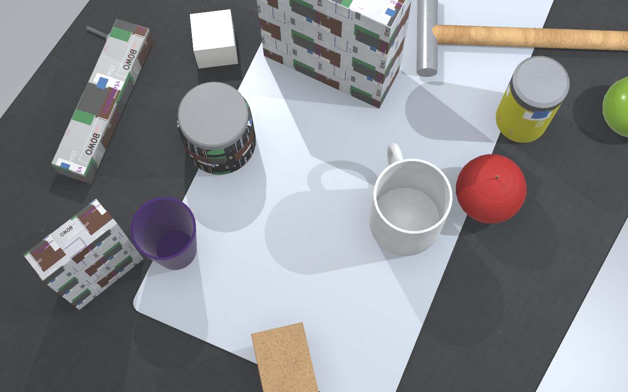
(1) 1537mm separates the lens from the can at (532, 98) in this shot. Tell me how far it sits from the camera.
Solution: It's 1537mm away.
